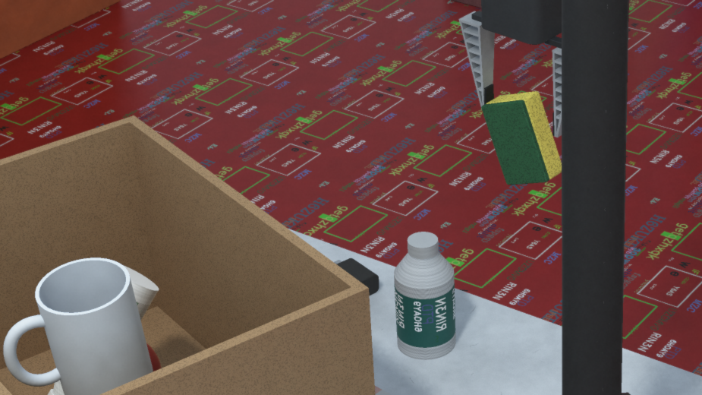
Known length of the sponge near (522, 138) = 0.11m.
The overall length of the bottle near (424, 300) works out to 0.16m.
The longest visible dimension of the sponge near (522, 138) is 0.11m.
